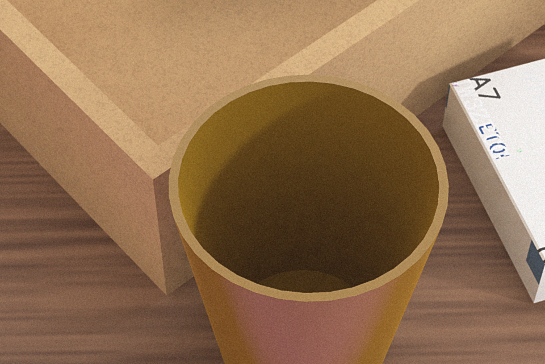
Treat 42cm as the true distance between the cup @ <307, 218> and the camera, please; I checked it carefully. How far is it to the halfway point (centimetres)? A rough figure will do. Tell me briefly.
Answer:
That comes to 21cm.
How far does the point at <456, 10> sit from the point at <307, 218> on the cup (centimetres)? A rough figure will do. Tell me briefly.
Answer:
I get 9cm.
